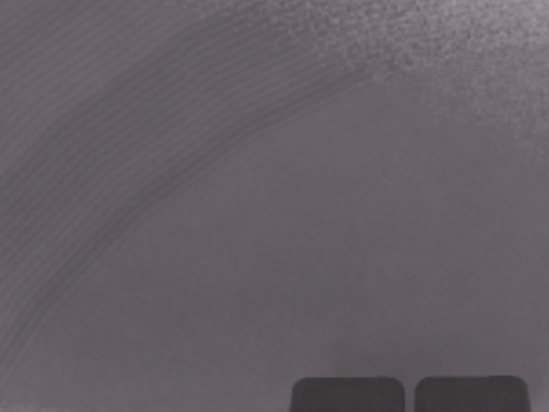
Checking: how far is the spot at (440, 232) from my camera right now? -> 121 mm
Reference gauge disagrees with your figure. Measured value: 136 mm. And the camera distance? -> 136 mm
